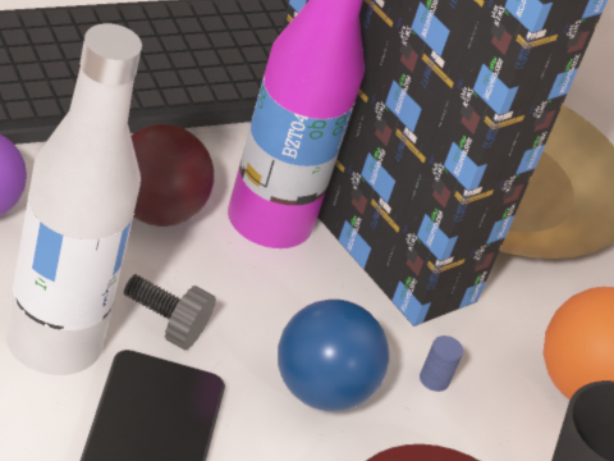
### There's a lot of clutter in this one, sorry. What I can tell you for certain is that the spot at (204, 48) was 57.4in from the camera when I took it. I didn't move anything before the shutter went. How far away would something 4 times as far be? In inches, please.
229.6

